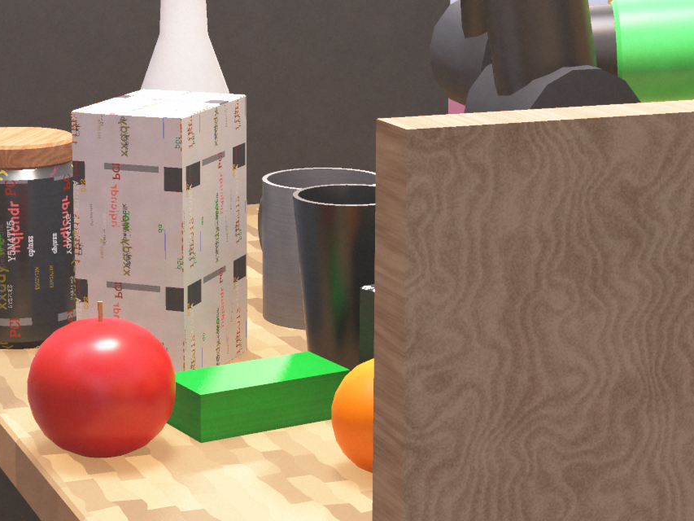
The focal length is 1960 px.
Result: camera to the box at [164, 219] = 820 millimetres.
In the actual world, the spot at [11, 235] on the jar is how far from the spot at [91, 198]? 70 millimetres
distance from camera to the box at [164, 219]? 820 millimetres
